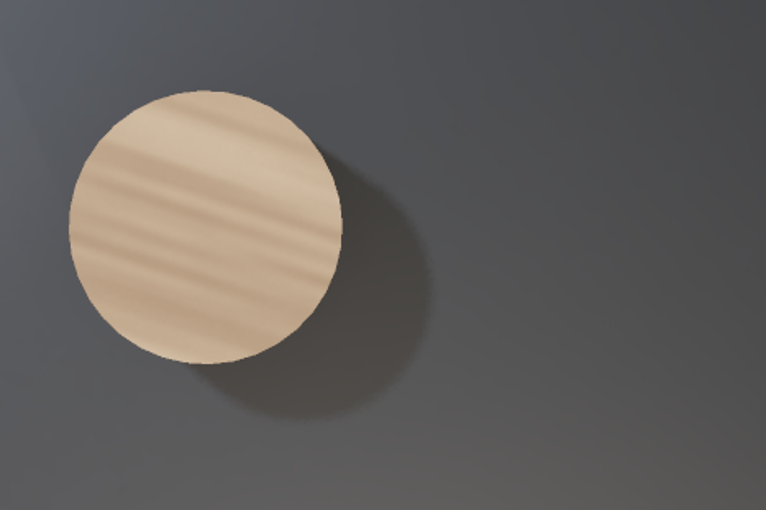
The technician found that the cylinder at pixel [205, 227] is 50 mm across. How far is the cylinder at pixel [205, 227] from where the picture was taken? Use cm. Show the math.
Actual span = 5.0 cm (from the question)
Edges: (83, 288), (327, 166)
Span in the image = sqrt((327 - 83)^2 + (288 - 166)^2) = 273 px
Focal length ≈ 3140 px
Distance = focal length * actual span / span in the image = 3140 * 5.0 / 273 = 57.5 cm
